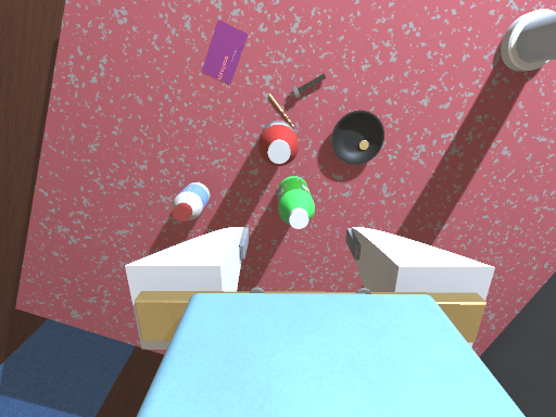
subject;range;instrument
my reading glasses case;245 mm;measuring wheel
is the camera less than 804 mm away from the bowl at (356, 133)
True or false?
True

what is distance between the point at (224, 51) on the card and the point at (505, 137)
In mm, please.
A straight line from the point at (224, 51) on the card to the point at (505, 137) would be 545 mm long.

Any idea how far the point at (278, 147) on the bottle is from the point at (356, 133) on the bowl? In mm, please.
The direct distance between the point at (278, 147) on the bottle and the point at (356, 133) on the bowl works out to 230 mm.

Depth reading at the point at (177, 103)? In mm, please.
The distance between the lens and the point at (177, 103) is 533 mm.

